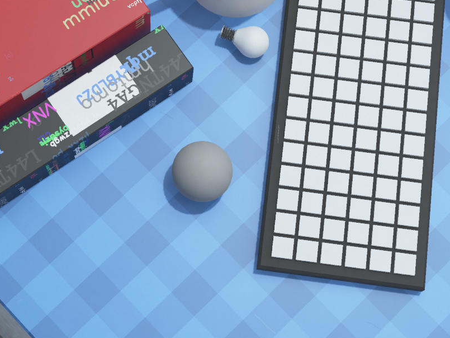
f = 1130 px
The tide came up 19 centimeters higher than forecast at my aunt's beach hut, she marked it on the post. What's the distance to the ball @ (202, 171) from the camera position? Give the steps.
Physical size ≈ 4.7 cm
Opposite edges: (171, 171), (232, 171)
Apparent size = 232 - 171 = 61 px
Distance from the camera = focal length × physical size / apparent size = 1130 × 4.7 / 61 = 87.1 cm
